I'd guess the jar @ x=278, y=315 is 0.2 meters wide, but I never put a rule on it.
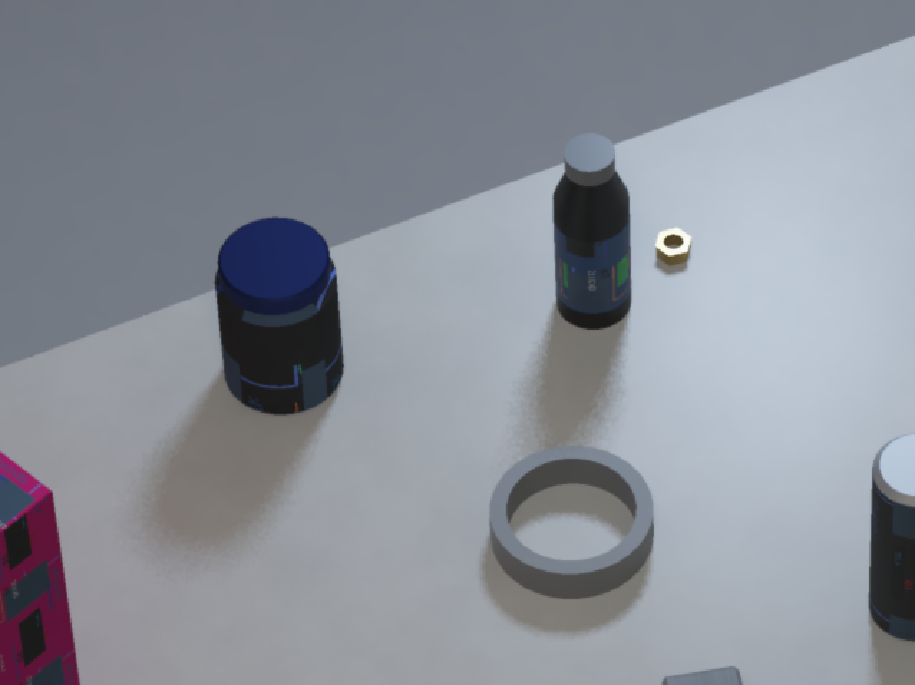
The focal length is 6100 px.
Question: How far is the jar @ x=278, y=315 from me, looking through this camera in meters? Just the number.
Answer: 3.58

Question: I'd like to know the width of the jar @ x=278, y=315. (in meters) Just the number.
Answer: 0.07

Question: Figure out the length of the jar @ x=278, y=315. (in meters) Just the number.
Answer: 0.12

